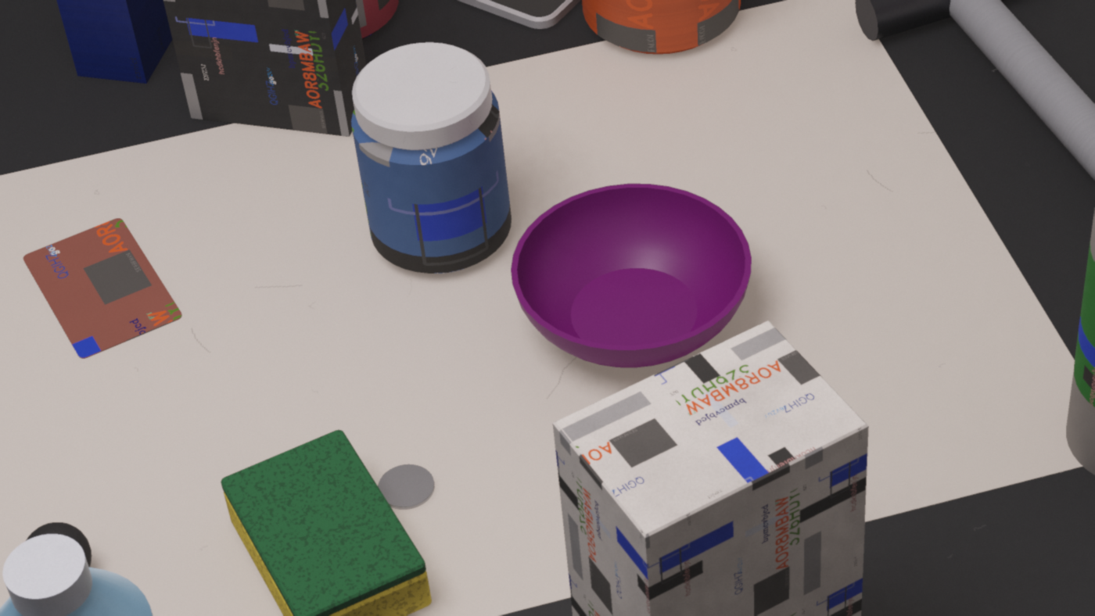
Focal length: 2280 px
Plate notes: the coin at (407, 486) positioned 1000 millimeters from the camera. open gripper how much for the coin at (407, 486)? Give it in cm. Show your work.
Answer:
Distance from the camera ≈ 100.0 cm (given)
Edges: (386, 499), (429, 472)
Apparent span = √((429 - 386)² + (499 - 472)²) = 51 px
Real span = distance from the camera × apparent span / focal length = 100.0 × 51 / 2280 = 2.2 cm
